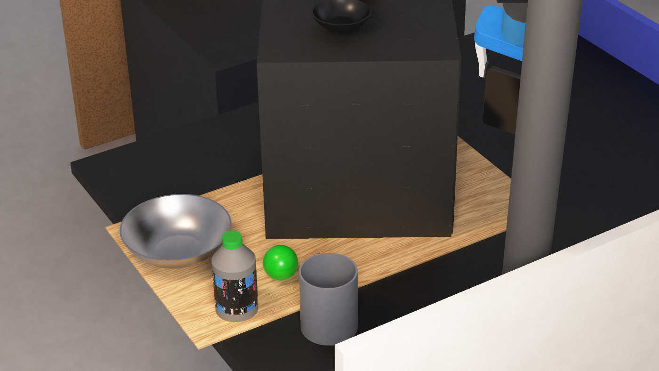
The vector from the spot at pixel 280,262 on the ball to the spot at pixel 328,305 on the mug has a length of 0.5 feet.
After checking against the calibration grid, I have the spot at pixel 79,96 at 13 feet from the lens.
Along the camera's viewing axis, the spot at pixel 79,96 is 13 feet out.
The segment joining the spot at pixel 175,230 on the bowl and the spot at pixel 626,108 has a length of 3 feet.
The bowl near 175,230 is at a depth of 7.5 feet.
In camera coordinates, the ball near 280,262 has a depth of 7.1 feet.
